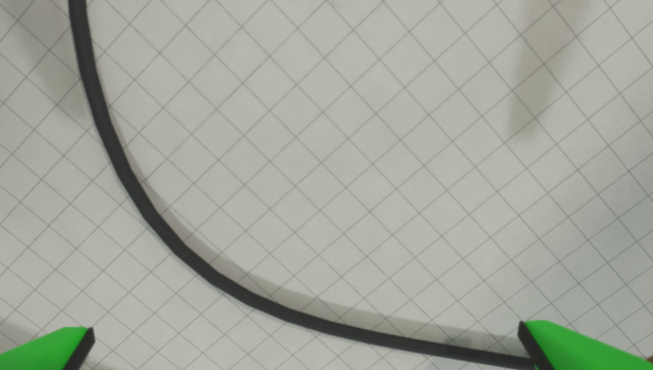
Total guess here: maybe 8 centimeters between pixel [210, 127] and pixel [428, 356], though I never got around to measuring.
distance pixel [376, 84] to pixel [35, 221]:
10 centimeters.
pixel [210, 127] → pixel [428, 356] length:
10 centimeters.
